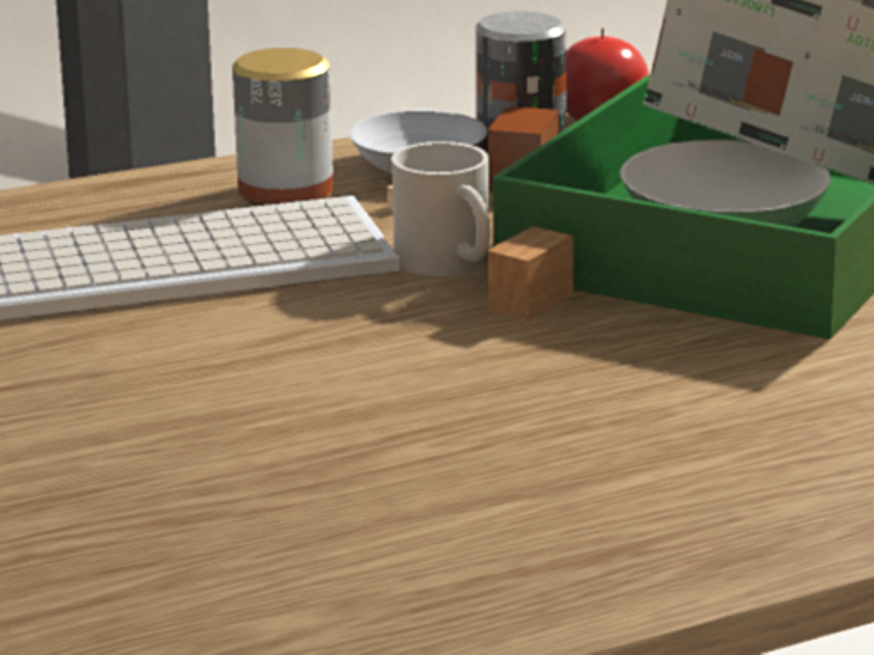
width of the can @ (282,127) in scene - 0.07 meters
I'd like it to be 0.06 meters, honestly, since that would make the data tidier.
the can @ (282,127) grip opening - 0.07 meters
